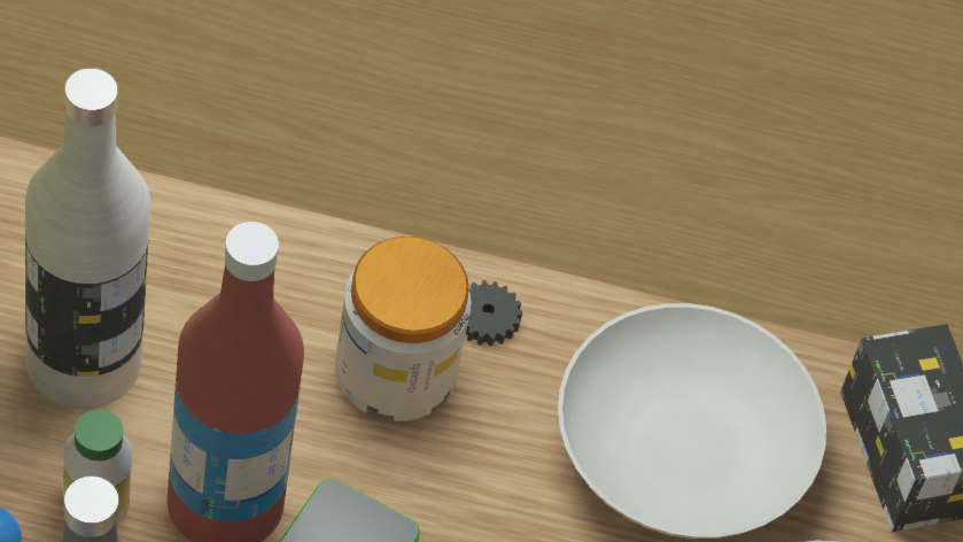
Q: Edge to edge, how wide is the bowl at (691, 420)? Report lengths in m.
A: approximately 0.18 m
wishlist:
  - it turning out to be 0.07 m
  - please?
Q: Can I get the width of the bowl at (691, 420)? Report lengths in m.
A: approximately 0.18 m
